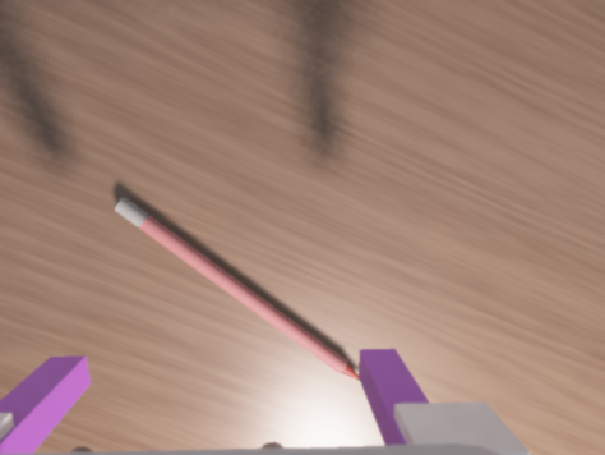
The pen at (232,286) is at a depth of 17.1 cm.
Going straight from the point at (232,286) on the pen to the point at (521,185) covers 13.9 cm.
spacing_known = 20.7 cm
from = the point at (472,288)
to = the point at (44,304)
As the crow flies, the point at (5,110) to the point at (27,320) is 9.6 cm.
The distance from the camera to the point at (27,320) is 17.3 cm.
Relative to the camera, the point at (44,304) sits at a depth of 17.3 cm.
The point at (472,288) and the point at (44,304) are 20.7 cm apart.
